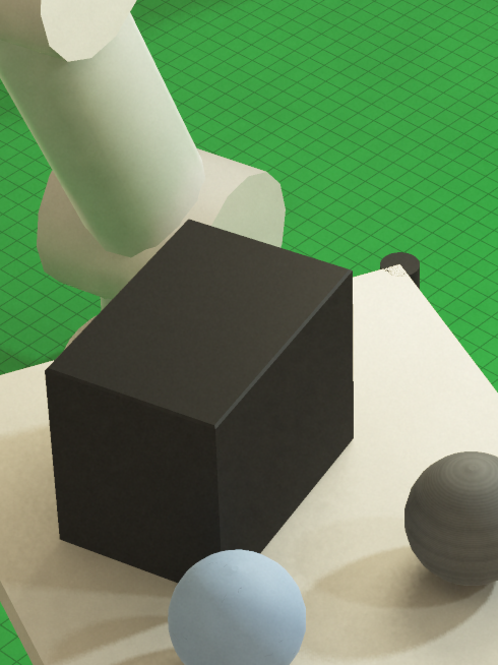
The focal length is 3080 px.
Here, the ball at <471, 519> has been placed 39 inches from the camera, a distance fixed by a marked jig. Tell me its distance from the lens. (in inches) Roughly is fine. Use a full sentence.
Seen from the camera, the ball at <471, 519> lies at a depth of 39 inches.
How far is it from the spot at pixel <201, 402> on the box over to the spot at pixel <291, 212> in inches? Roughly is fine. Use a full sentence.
The direct distance between the spot at pixel <201, 402> on the box and the spot at pixel <291, 212> works out to 28 inches.
